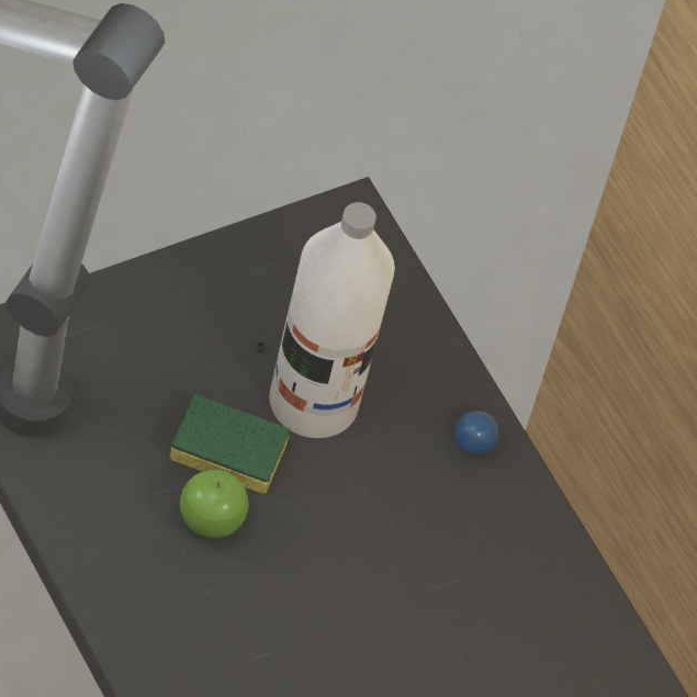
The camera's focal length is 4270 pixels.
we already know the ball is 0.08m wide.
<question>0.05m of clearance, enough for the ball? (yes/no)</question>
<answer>no</answer>
